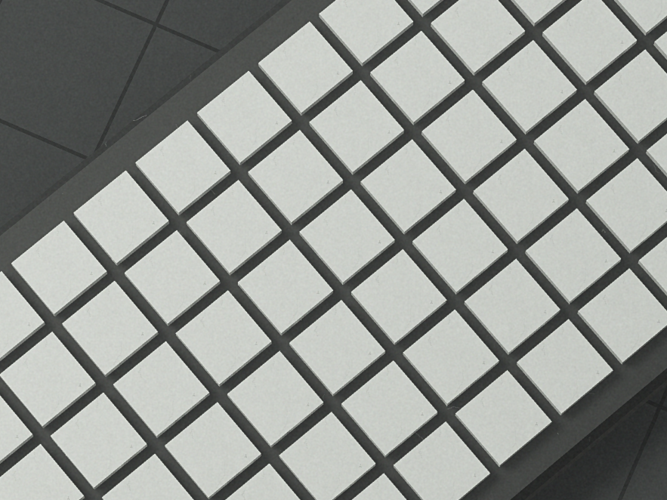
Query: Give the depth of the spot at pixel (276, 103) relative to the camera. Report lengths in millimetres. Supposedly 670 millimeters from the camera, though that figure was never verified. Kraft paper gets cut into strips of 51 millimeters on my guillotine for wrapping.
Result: About 935 millimeters.
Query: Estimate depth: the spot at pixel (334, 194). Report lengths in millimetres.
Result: Somewhere near 933 millimeters.
